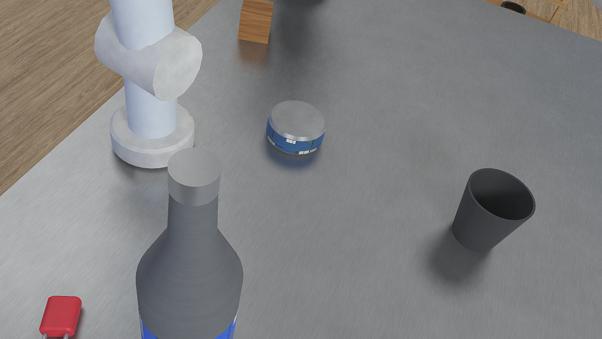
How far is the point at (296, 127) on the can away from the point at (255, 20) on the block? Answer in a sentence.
Going straight from the point at (296, 127) on the can to the point at (255, 20) on the block covers 26 centimeters.
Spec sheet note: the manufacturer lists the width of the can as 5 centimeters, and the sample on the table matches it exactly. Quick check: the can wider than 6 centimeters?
no
